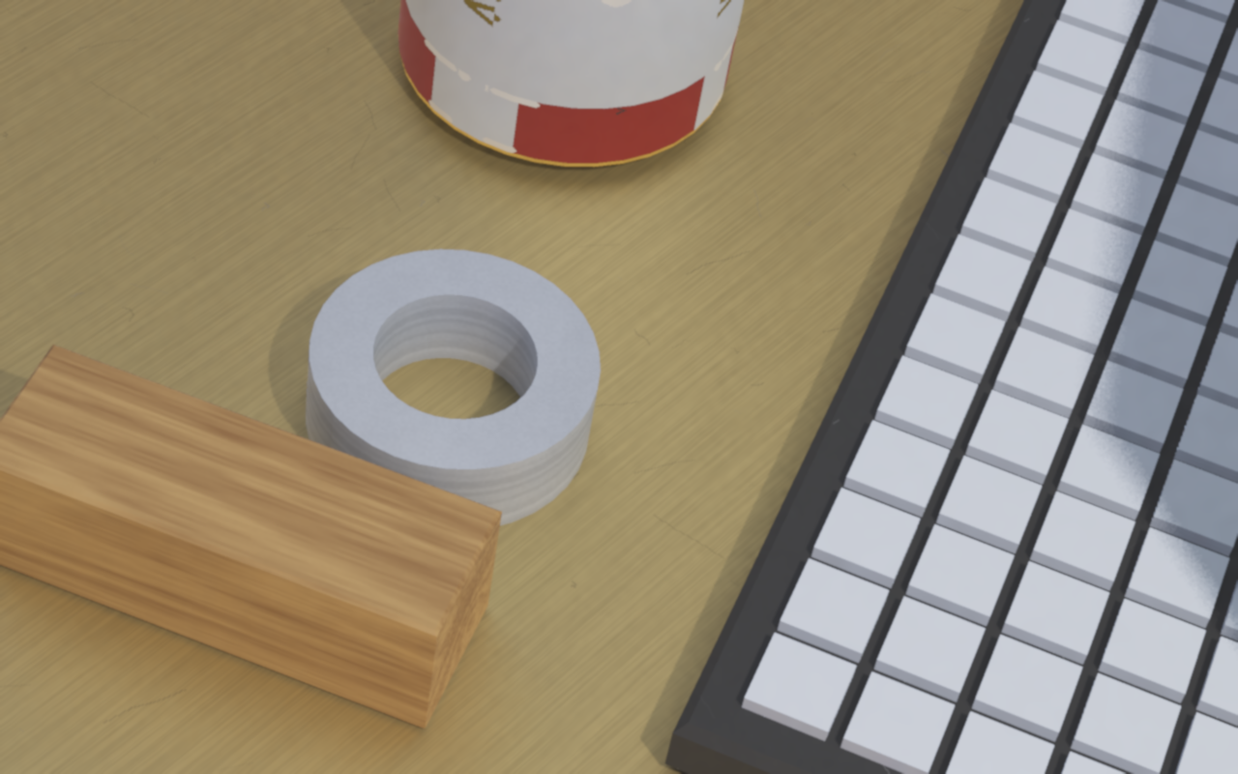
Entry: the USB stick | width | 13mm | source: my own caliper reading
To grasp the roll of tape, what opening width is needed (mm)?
57
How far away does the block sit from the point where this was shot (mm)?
492
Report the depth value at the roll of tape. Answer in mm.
557
